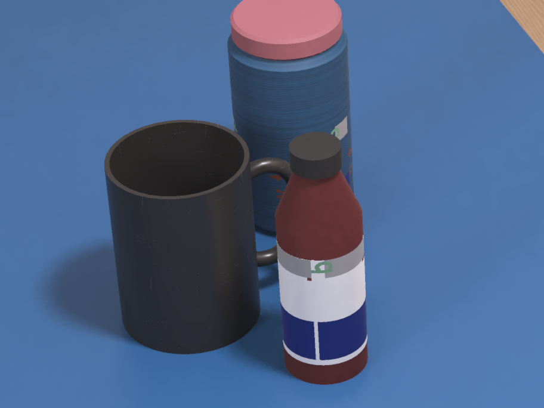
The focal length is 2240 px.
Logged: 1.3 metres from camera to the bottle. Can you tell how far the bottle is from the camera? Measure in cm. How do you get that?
Distance = 130.0 cm (as stated)
Answer: 130.0 cm
